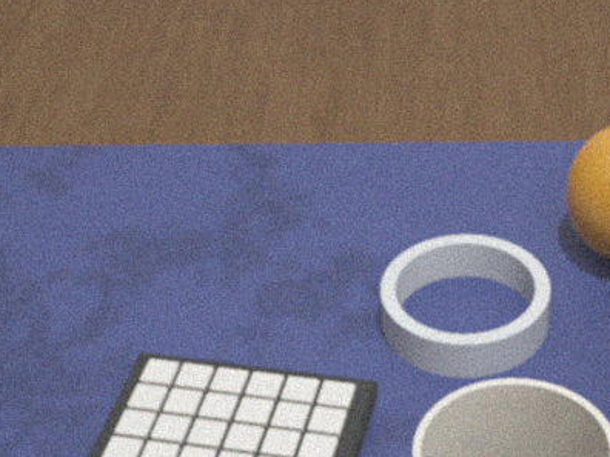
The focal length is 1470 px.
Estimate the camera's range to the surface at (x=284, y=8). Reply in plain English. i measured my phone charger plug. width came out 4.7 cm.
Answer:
Looks like 264.1 cm.
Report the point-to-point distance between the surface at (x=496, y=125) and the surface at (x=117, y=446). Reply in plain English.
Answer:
Looks like 165 cm.
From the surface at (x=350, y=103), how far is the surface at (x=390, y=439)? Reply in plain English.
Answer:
Around 167.3 cm, point to point.
